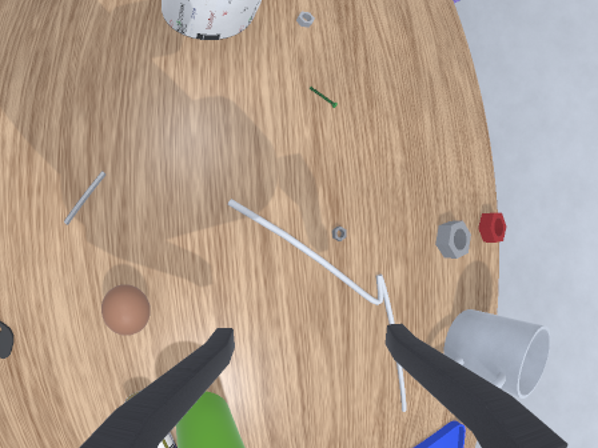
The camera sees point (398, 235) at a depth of 25.7 centimeters.
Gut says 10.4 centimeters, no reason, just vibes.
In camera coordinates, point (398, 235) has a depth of 25.7 centimeters.
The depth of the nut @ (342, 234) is 23.4 centimeters.
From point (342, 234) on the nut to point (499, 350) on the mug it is 17.7 centimeters.
